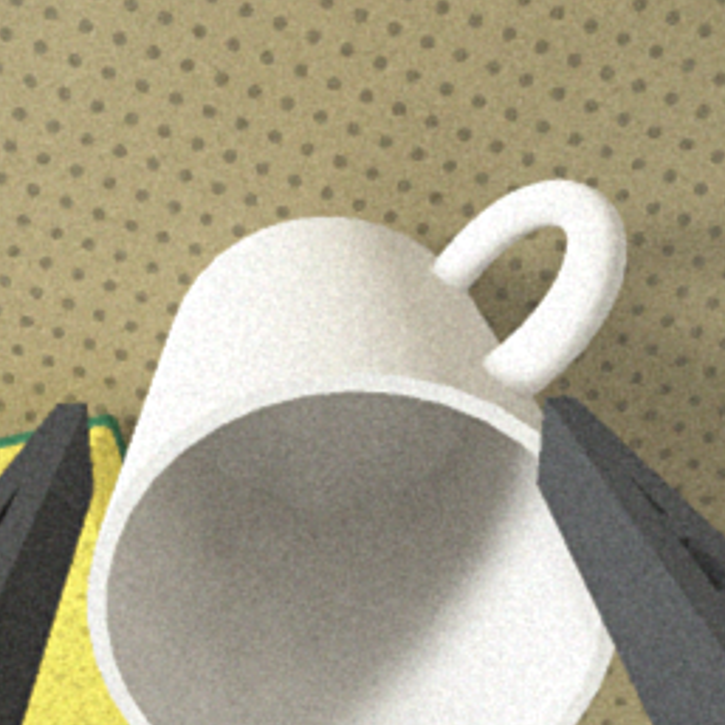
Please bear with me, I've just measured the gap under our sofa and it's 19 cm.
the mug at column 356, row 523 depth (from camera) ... 24 cm.
